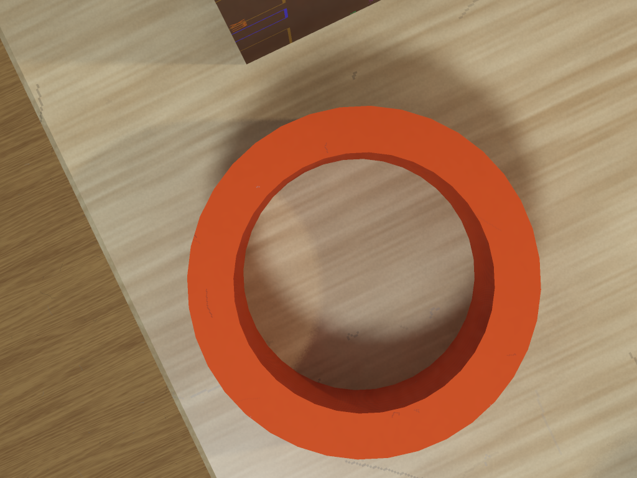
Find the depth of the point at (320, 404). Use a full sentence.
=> The z-distance from the camera to the point at (320, 404) is 368 mm.
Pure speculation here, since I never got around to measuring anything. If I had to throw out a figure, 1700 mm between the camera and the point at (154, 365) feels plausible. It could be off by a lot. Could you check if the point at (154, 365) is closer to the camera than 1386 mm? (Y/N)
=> Y
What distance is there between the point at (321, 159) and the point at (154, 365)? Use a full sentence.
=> The 3D distance between the point at (321, 159) and the point at (154, 365) comes to 853 mm.
